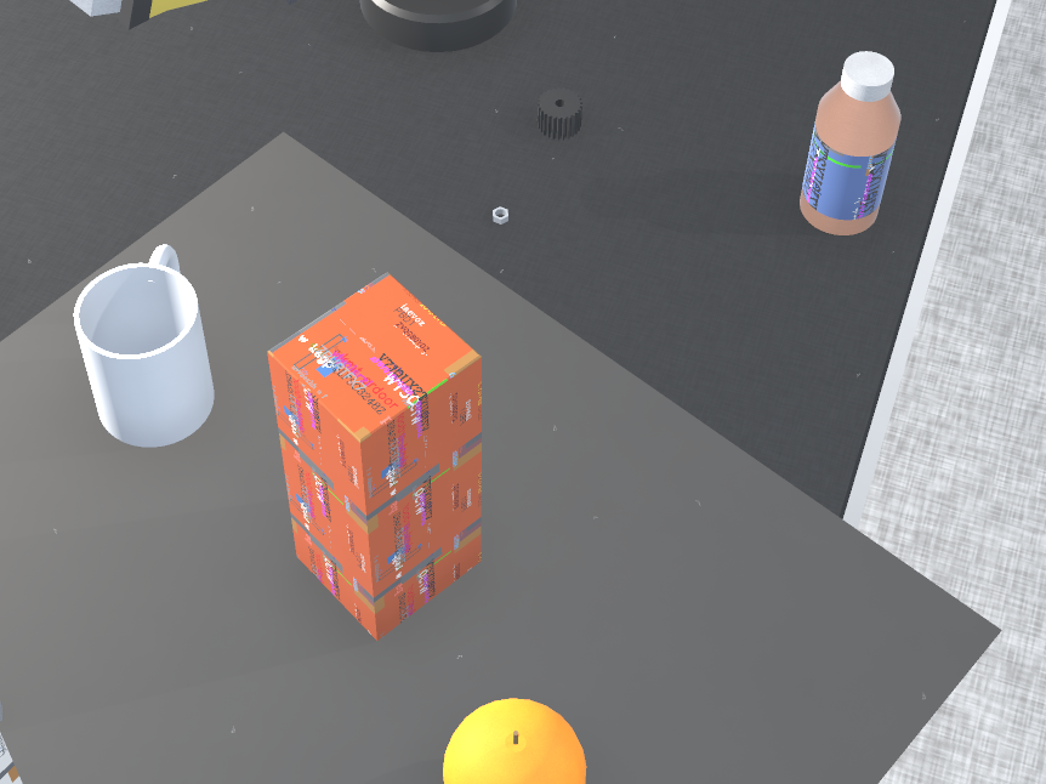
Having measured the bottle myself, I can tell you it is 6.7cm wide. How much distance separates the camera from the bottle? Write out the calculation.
Physical size = 6.7 cm, as given
Opposite edges: (813, 134), (892, 152)
Size in the image = √((892 - 813)² + (152 - 134)²) = 81 px
Focal length ≈ 1870 px
Depth = focal length × physical size / size in the image = 1870 × 6.7 / 81 = 154.7 cm
